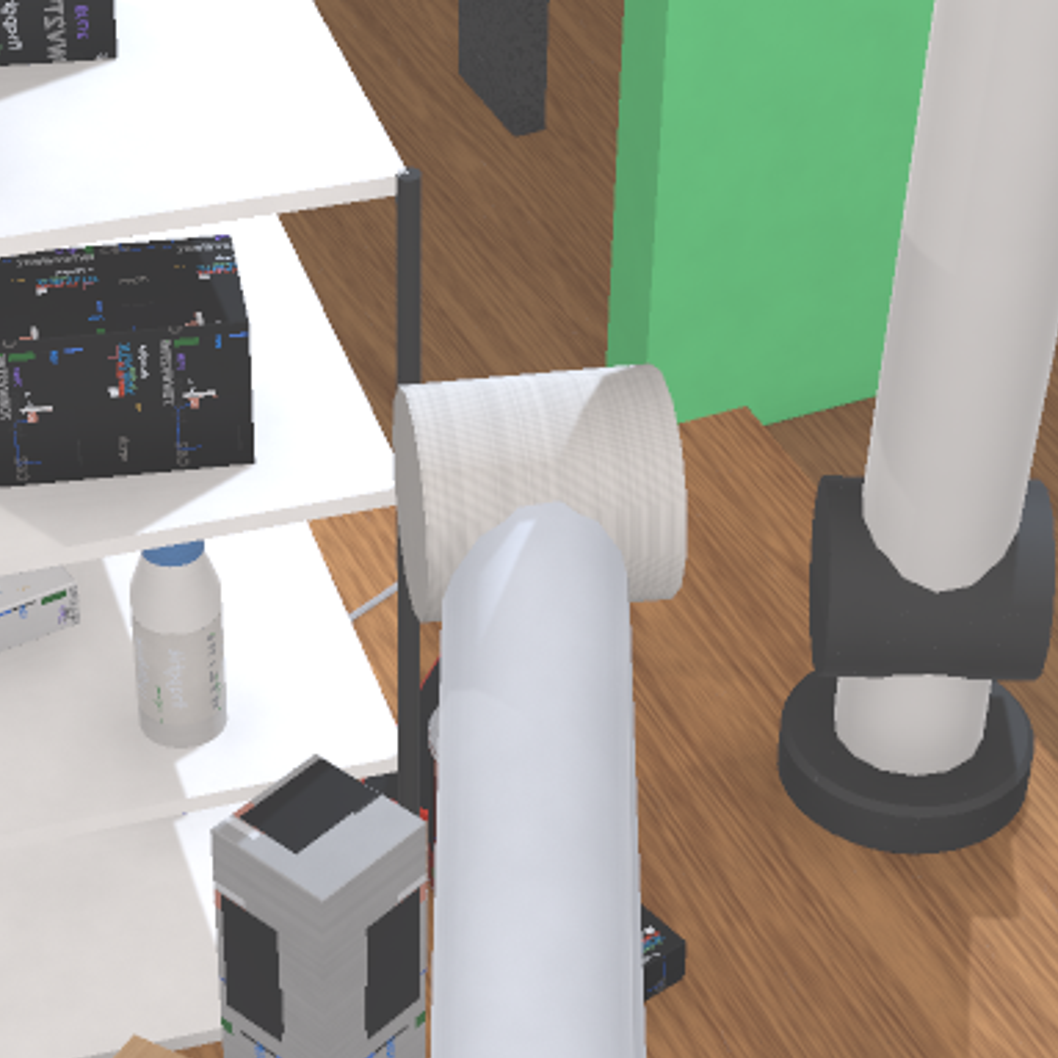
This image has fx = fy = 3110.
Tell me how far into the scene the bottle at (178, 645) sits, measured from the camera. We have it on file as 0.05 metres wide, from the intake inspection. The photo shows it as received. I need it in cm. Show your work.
True size ≈ 5.0 cm (given)
Edges: (133, 648), (221, 641)
Size in the image = √((221 − 133)² + (648 − 641)²) = 88 px
Distance from the camera = focal length × true size ÷ size in the image = 3110 × 5.0 ÷ 88 = 176.7 cm
